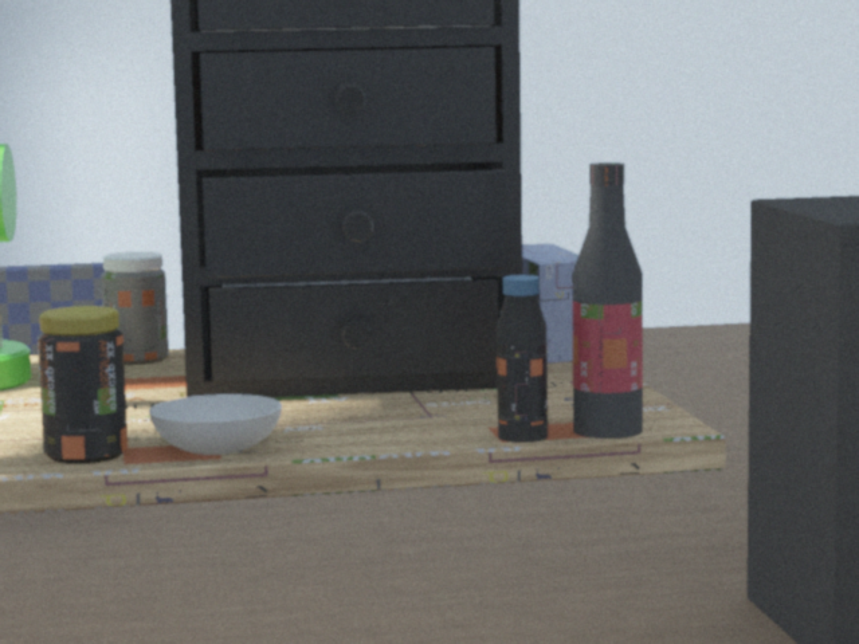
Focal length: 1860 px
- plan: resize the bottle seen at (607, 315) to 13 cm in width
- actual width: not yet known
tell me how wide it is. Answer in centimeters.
Probably around 6 cm.

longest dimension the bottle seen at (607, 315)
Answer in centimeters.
It comes to about 23 cm.

